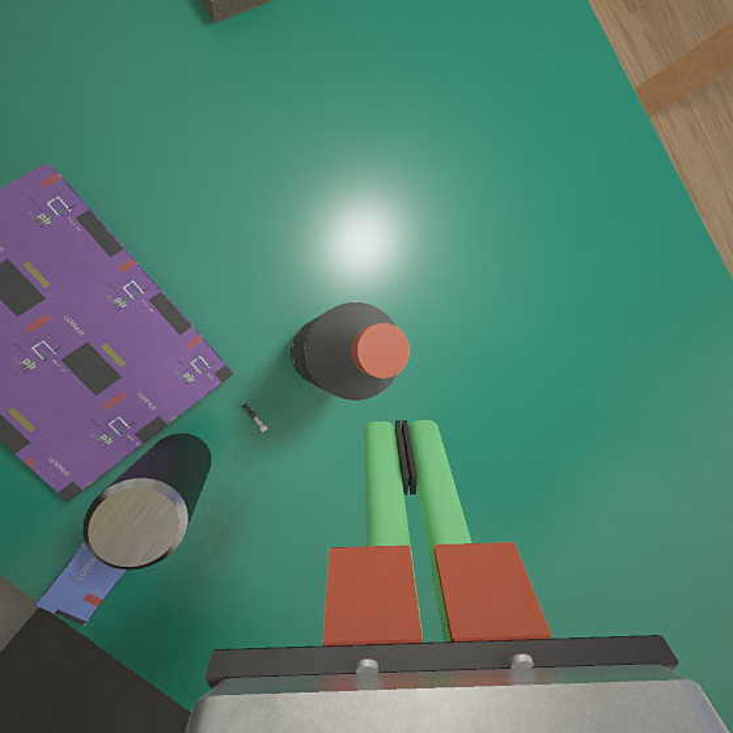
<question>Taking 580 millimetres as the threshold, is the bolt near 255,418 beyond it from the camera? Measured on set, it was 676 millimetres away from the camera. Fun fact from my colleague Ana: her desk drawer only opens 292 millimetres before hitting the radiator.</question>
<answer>Yes</answer>
